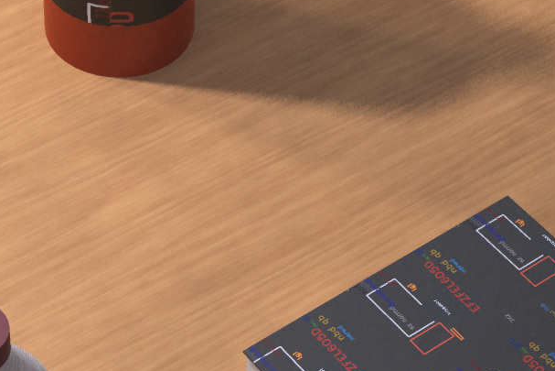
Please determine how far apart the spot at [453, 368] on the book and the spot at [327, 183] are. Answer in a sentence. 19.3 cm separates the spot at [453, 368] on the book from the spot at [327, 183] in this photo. I get 19.3 cm.
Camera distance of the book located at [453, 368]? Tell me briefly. 124.8 cm from the camera.
